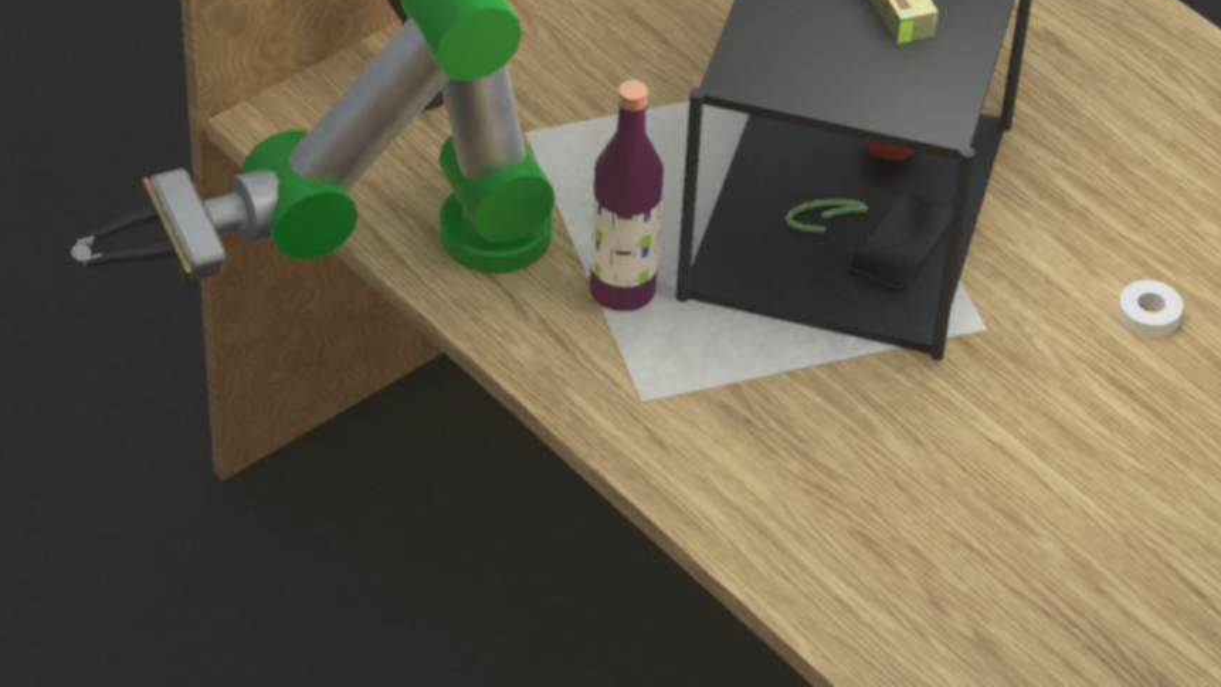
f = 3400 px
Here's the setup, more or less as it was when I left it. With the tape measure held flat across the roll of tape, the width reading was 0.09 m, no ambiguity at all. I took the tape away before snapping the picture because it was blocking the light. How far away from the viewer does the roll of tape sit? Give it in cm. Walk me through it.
Real size ~ 9.0 cm (as stated)
Edges: (1119, 308), (1182, 308)
Apparent size = 1182 - 1119 = 63 px
Depth = focal length * real size / apparent size = 3400 * 9.0 / 63 = 485.7 cm
